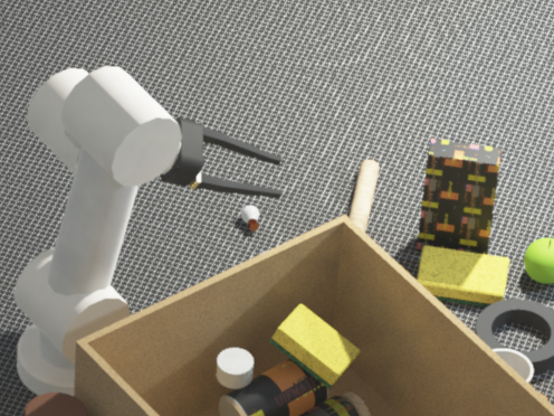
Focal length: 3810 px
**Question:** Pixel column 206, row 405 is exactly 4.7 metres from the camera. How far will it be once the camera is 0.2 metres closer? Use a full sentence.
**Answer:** Going by the figure you gave, it's 4.5 metres.

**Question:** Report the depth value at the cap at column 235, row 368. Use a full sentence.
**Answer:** The distance between the lens and the cap at column 235, row 368 is 4.57 metres.

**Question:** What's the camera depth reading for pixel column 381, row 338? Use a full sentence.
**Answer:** The z-distance from the camera to pixel column 381, row 338 is 4.69 metres.

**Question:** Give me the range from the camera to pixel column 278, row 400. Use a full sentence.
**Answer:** The camera is separated from pixel column 278, row 400 by 4.57 metres.

